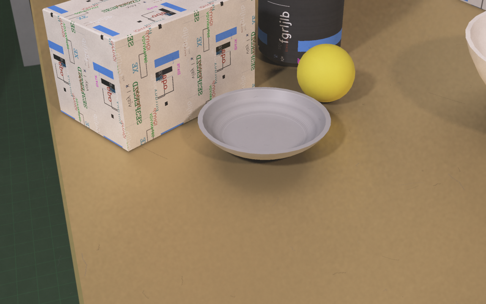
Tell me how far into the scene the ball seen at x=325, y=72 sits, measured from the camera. Approximately 42.2 cm
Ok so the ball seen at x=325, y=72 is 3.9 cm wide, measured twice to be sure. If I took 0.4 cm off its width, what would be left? 3.5 cm
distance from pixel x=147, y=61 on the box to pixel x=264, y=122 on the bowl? Approximately 8.7 cm
